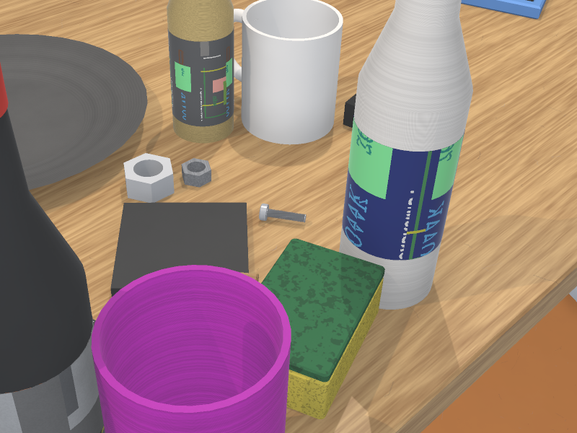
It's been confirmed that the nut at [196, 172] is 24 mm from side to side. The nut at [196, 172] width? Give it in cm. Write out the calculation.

True size ≈ 2.4 cm (from the question)
There's nothing to calculate: the width is 2.4 cm.
